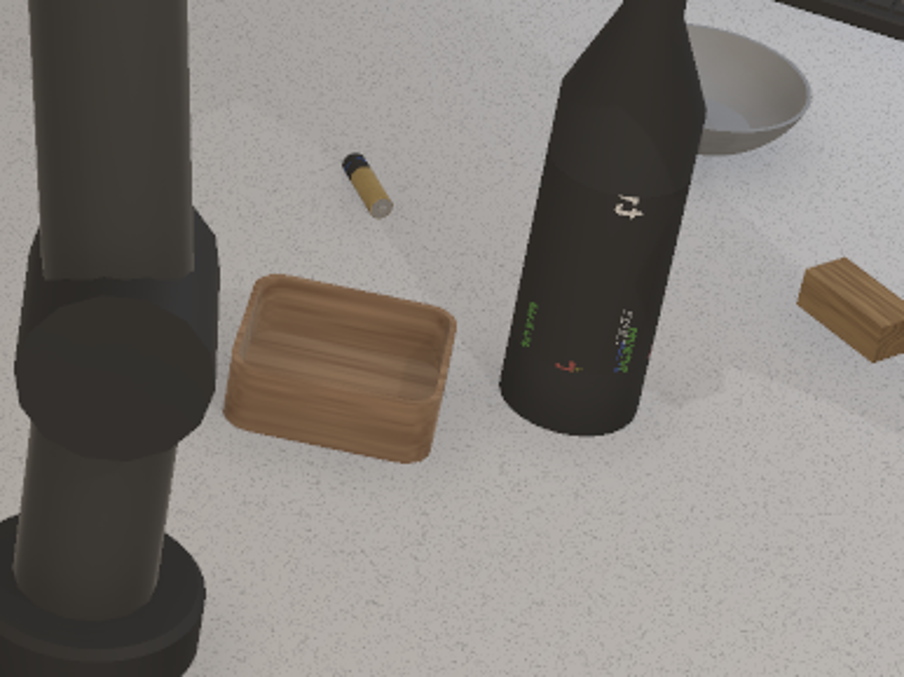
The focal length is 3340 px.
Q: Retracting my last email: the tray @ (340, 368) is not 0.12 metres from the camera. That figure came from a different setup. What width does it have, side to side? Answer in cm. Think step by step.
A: Distance ~ 176.8 cm
Opposite edges: (235, 346), (444, 390)
Size in the image = sqrt((444 - 235)**2 + (390 - 346)**2) = 214 px
Real size = distance * size in the image / focal length = 176.8 * 214 / 3340 = 11.3 cm
